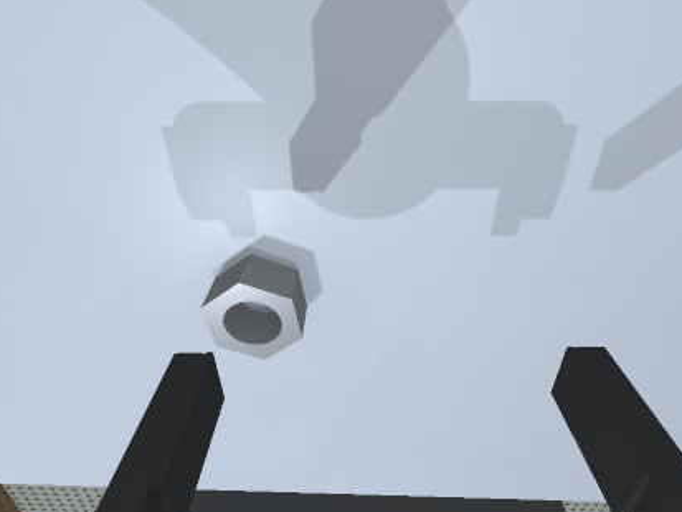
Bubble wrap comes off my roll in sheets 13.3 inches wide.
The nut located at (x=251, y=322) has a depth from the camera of 7.4 inches.
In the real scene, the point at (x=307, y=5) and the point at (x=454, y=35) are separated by 1.9 inches, point to point.
